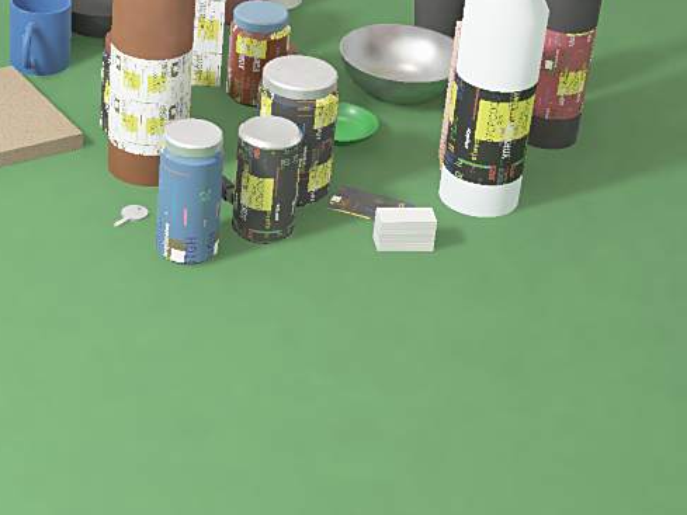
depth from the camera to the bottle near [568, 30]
2.14 m
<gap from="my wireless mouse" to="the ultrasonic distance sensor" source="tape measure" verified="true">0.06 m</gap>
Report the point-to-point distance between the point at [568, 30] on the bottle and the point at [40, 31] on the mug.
0.62 m
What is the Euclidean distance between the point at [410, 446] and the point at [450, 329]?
0.2 m
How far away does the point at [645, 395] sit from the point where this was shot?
1.83 m
